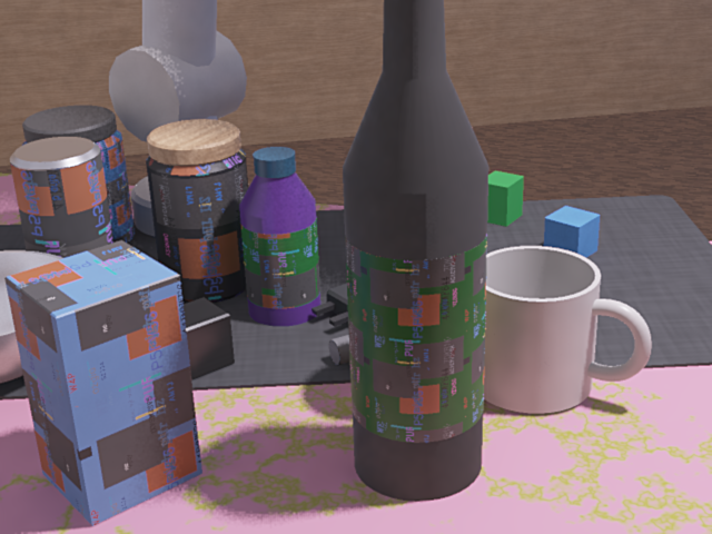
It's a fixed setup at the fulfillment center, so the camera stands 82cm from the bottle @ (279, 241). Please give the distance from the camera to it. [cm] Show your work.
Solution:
Distance = 82.0 cm (your figure)
No estimate is needed, so the answer is 82.0 cm.
